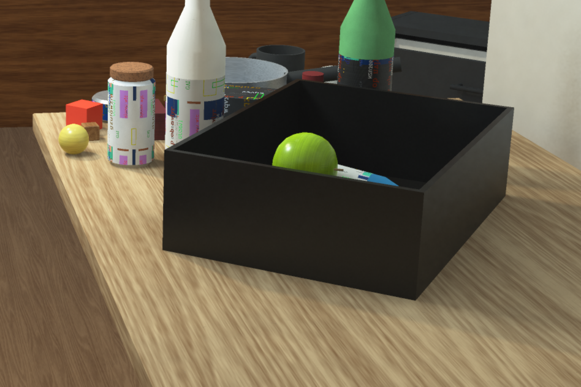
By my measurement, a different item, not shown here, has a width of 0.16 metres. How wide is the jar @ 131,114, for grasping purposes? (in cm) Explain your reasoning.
Depth ≈ 179.5 cm
Edge pixels: (108, 114), (154, 114)
Size in pixels = 154 − 108 = 46 px
Focal length ≈ 1320 px
Real size = depth × size in pixels ÷ focal length = 179.5 × 46 ÷ 1320 = 6.3 cm
